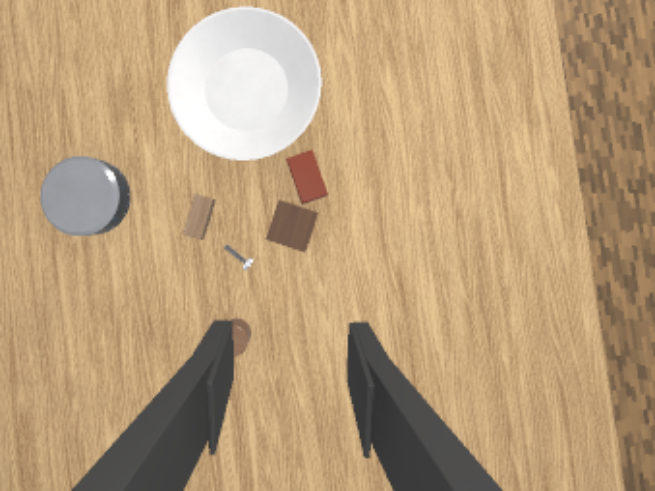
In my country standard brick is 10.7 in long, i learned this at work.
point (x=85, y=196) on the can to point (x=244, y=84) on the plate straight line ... 8.2 in
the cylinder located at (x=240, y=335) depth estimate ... 15 in
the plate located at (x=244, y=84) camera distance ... 15.1 in
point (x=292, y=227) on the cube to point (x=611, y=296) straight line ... 49.6 in
